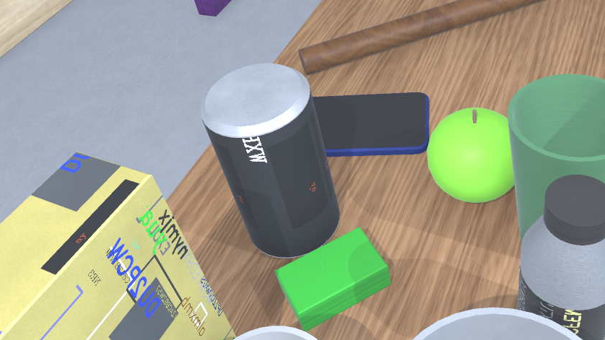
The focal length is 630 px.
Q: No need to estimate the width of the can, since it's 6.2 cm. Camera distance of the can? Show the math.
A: Real size ~ 6.2 cm (from the question)
Endpoints: (226, 179), (322, 141)
Size in the image = sqrt((322 - 226)**2 + (179 - 141)**2) = 103 px
Depth = focal length * real size / size in the image = 630 * 6.2 / 103 = 37.9 cm
